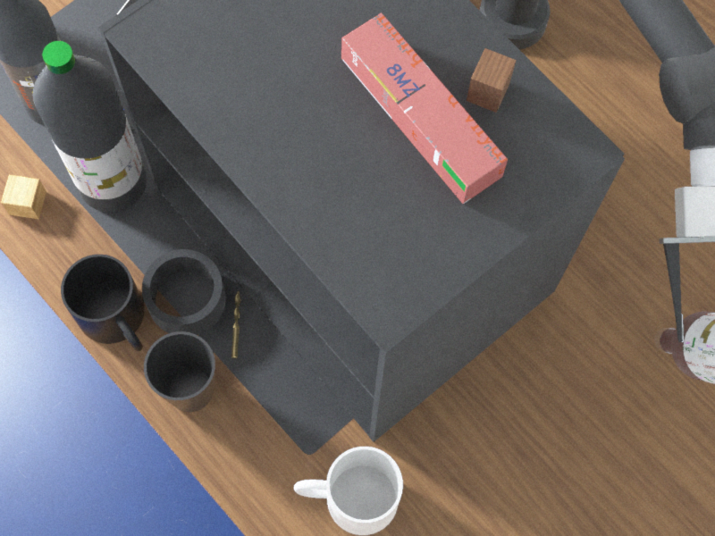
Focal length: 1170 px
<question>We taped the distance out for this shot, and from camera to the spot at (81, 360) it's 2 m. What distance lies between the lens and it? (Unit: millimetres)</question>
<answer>2000 mm</answer>
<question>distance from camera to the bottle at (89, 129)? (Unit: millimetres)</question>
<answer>1077 mm</answer>
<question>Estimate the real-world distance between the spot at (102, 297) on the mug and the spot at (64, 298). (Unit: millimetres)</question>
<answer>78 mm</answer>
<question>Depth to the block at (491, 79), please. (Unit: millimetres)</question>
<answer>909 mm</answer>
